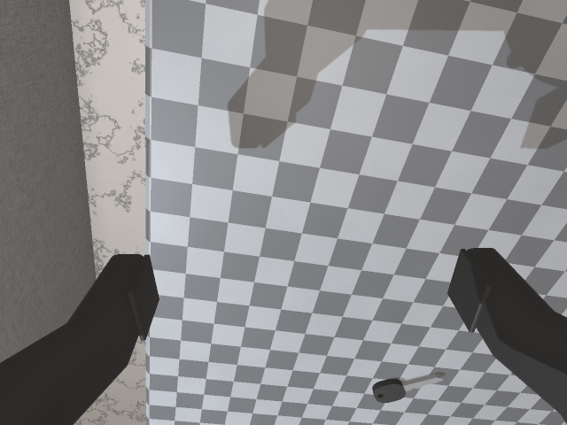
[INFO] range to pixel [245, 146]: 144 mm
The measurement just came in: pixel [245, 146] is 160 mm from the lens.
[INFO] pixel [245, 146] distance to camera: 160 mm
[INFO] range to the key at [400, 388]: 252 mm
